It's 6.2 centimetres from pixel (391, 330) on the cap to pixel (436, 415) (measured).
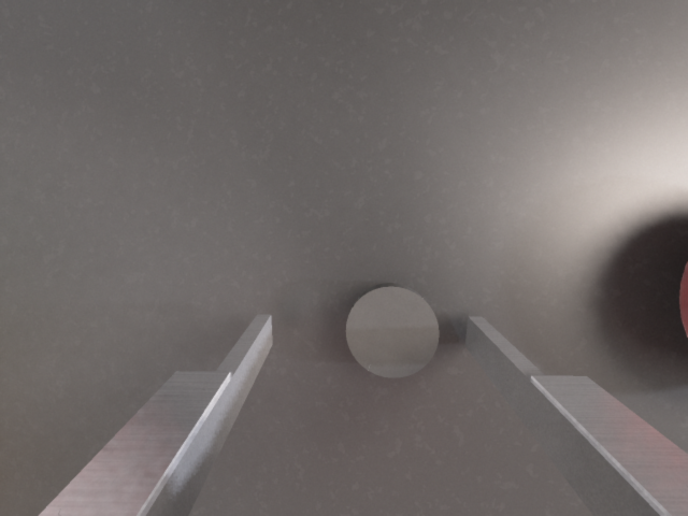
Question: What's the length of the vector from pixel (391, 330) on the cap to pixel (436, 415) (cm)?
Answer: 6.2 centimetres

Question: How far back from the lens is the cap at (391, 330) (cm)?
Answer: About 15 centimetres

